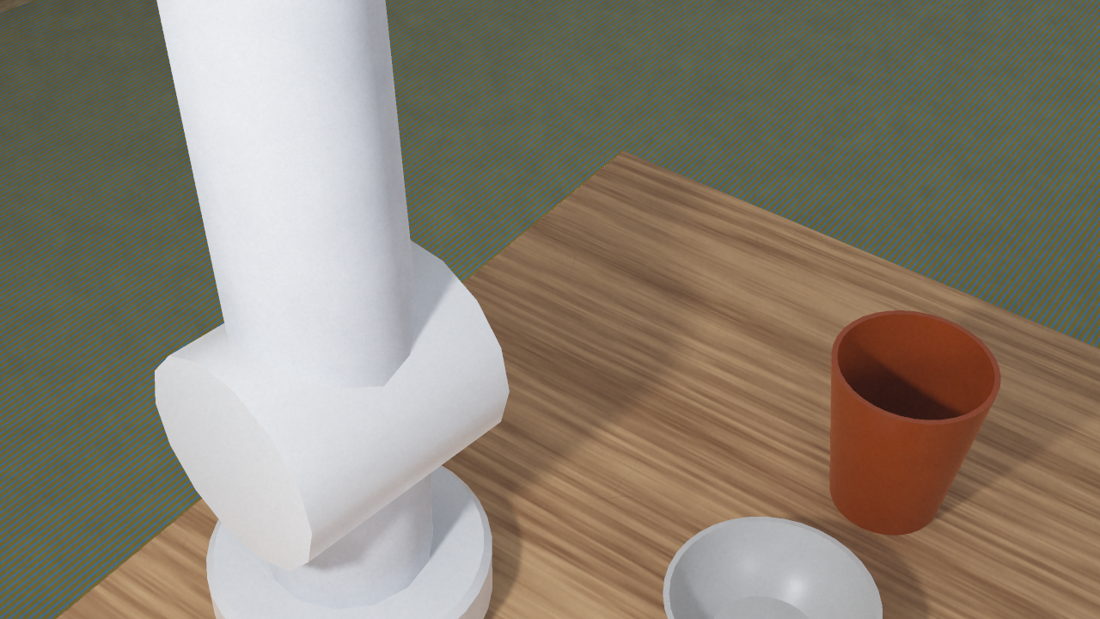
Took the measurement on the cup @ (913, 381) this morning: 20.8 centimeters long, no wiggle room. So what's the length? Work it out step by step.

Physical span = 20.8 cm (from the question)
So the length is 20.8 cm.
